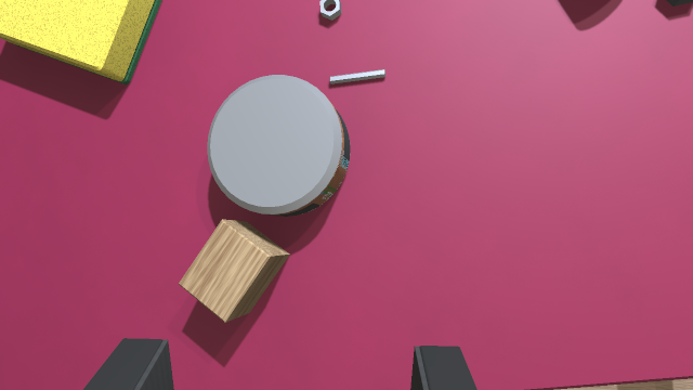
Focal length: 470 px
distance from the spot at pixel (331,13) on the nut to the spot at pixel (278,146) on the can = 100 mm
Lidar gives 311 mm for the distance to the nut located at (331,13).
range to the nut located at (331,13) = 311 mm
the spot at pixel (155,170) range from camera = 333 mm
